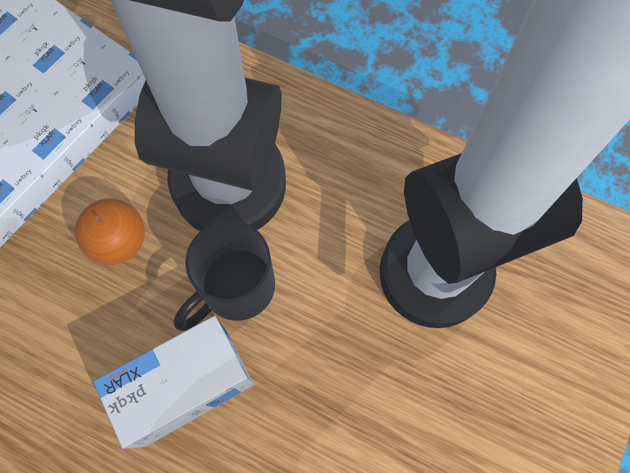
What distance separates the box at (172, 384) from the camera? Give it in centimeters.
51
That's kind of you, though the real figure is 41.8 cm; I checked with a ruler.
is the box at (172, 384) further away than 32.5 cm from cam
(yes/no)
yes
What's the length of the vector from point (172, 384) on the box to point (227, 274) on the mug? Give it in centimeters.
11.7
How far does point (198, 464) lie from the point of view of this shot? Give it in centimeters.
46.2
